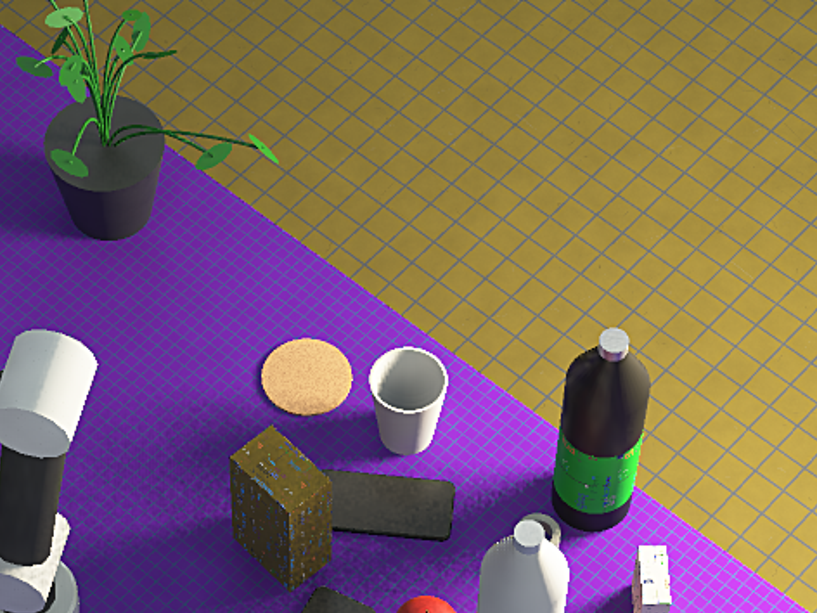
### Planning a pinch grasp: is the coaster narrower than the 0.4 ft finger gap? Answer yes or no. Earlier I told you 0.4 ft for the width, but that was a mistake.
Yes.

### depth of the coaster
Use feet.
11.1 ft.

